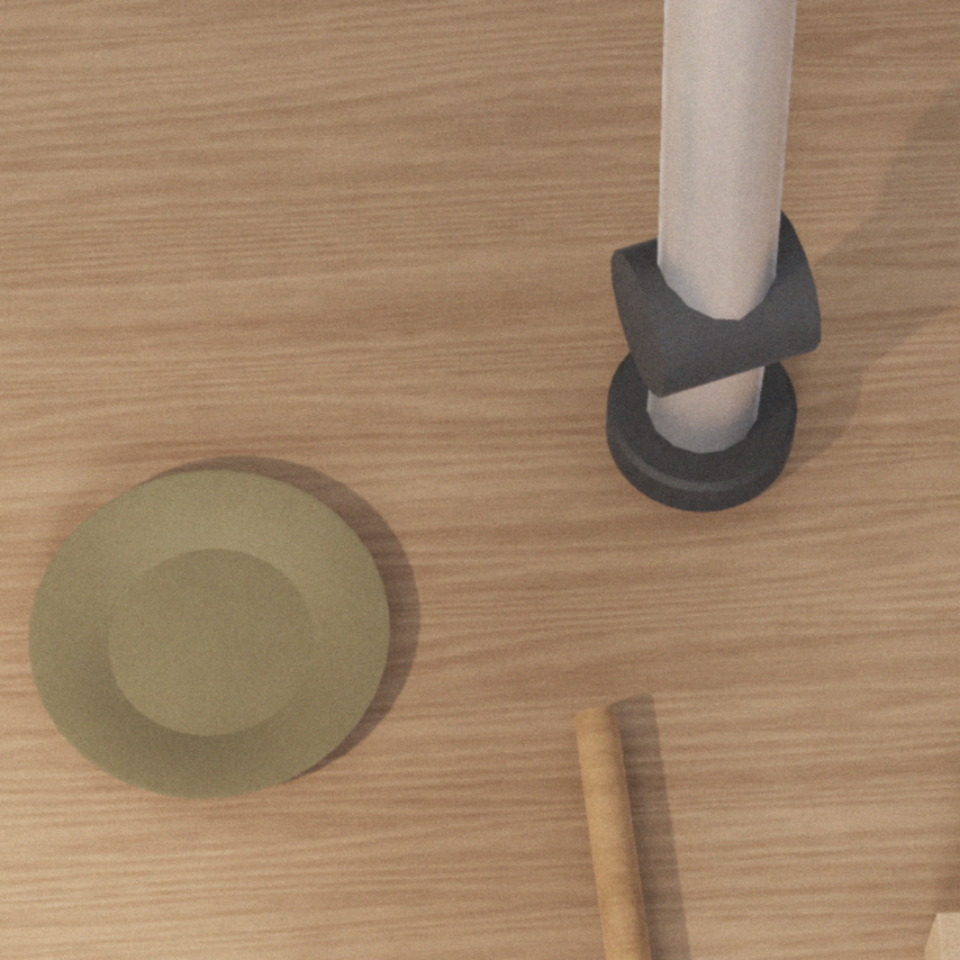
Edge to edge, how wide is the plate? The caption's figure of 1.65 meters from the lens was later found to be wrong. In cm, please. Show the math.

Depth ≈ 196.6 cm
Edges: (28, 644), (388, 625)
Size in pixels = √((388 − 28)² + (644 − 625)²) = 361 px
Focal length ≈ 3390 px
Actual size = depth × size in pixels / focal length = 196.6 × 361 / 3390 = 20.9 cm
